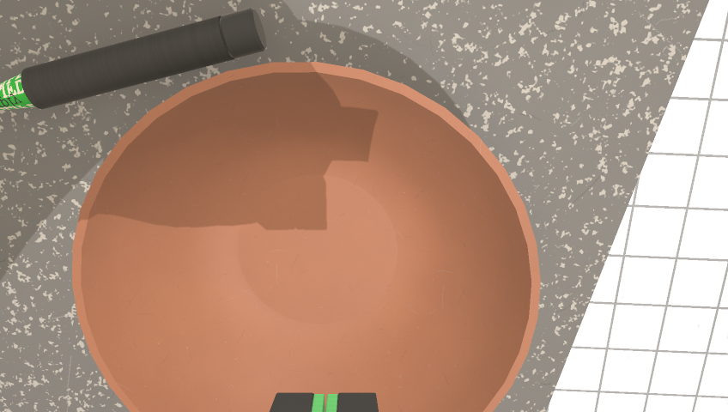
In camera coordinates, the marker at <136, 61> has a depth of 0.209 metres.
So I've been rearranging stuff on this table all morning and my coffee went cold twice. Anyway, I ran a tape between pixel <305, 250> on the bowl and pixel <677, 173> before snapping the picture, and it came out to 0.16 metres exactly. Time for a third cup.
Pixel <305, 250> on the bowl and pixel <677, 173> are 0.16 metres apart.
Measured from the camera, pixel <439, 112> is 0.19 metres away.
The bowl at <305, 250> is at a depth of 0.255 metres.
